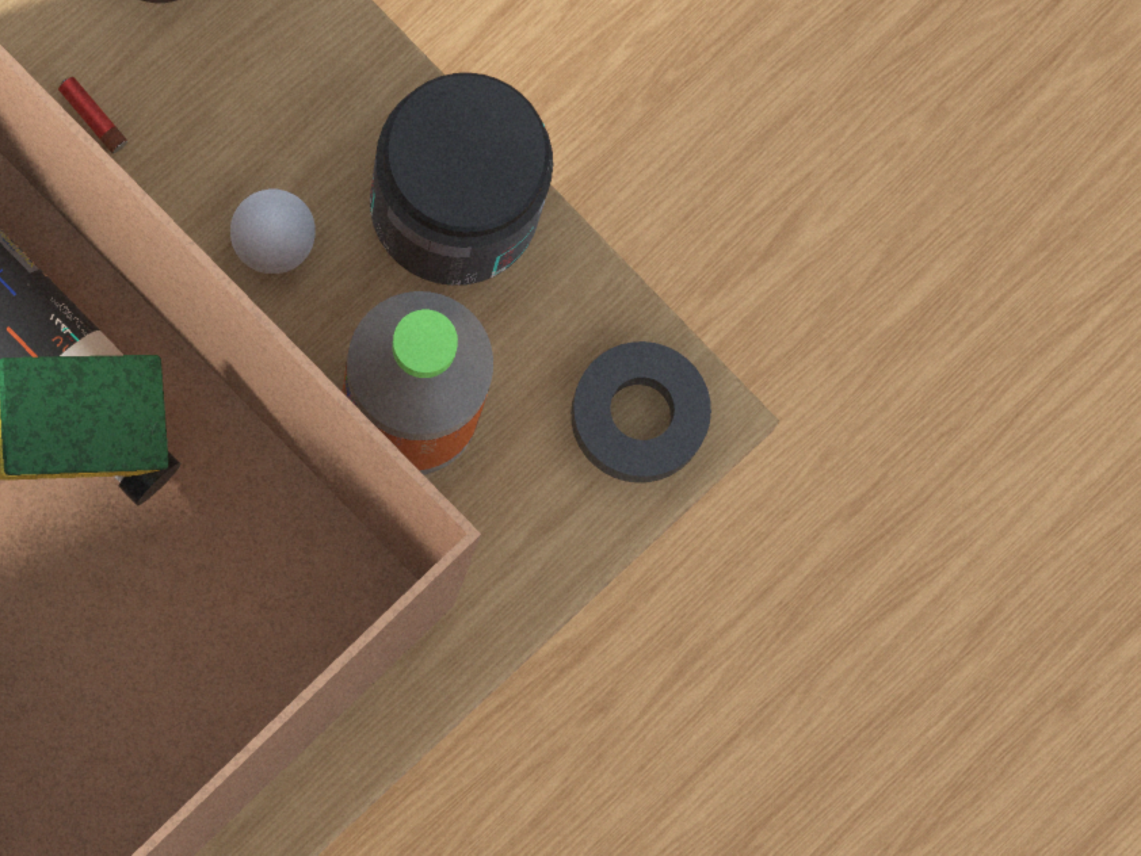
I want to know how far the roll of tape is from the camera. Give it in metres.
2.06 m.

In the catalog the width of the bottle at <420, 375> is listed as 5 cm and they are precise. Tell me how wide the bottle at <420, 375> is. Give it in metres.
0.05 m wide.

